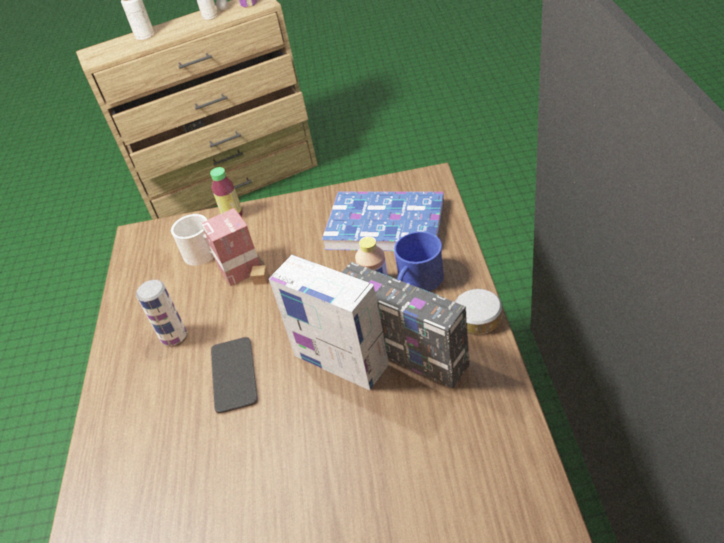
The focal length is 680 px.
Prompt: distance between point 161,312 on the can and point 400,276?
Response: Approx. 17.4 inches.

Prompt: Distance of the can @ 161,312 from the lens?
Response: Approx. 49.1 inches.

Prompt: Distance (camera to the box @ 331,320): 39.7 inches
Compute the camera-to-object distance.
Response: 39.7 inches.

